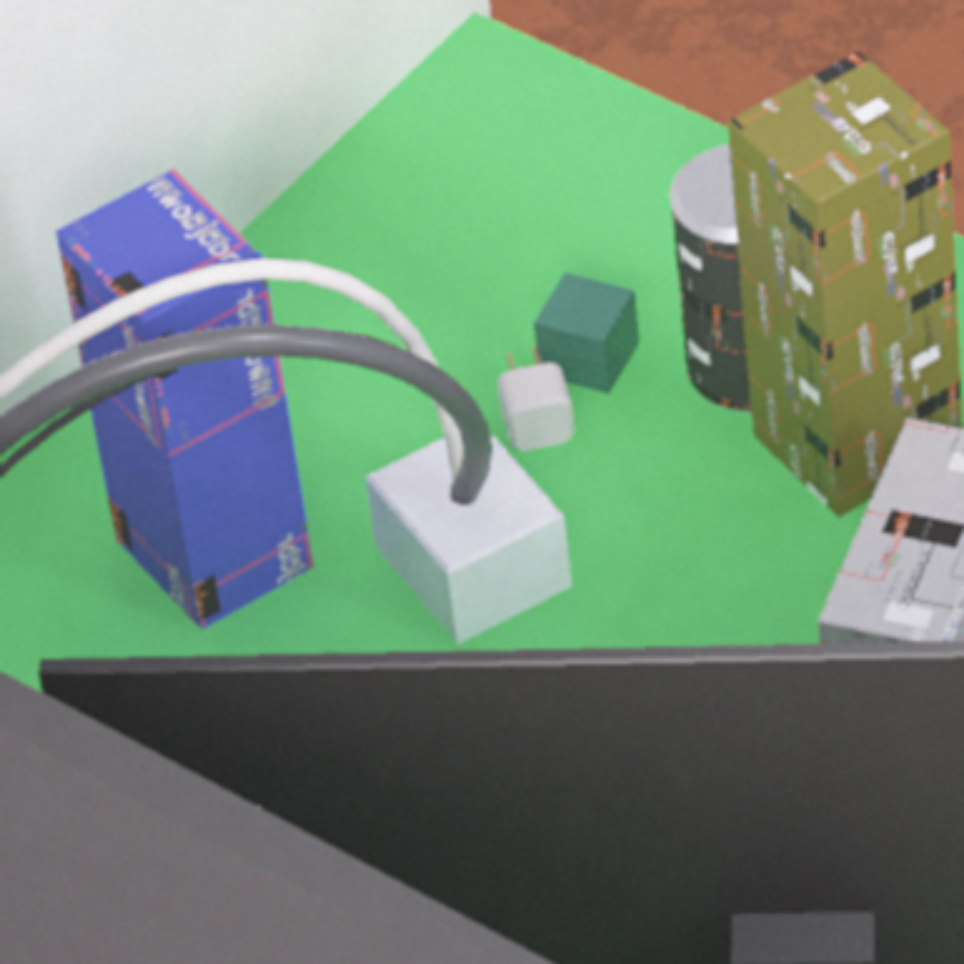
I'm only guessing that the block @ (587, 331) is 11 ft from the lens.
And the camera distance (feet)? 10
